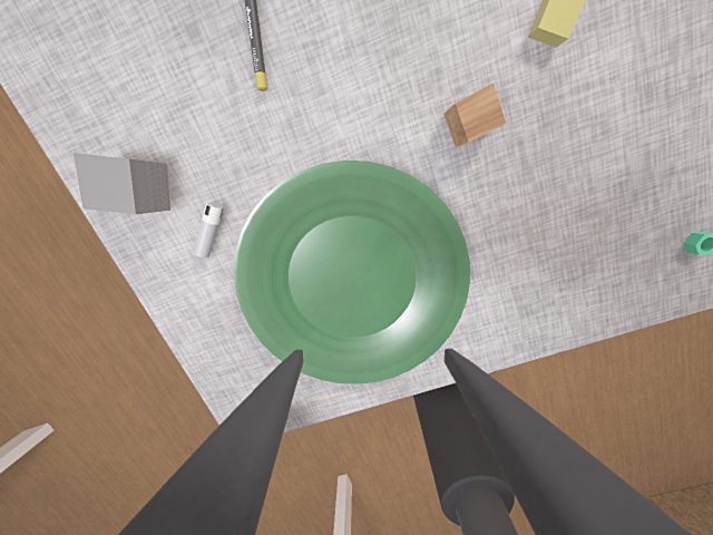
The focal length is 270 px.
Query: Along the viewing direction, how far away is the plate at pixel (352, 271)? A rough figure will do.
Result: 27 cm.
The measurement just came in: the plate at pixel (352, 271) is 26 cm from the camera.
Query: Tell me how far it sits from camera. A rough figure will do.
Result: 26 cm.
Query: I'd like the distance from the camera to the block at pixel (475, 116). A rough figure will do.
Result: 20 cm.
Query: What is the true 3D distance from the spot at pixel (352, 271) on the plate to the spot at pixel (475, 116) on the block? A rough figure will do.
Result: 16 cm.
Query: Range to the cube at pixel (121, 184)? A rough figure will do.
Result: 20 cm.
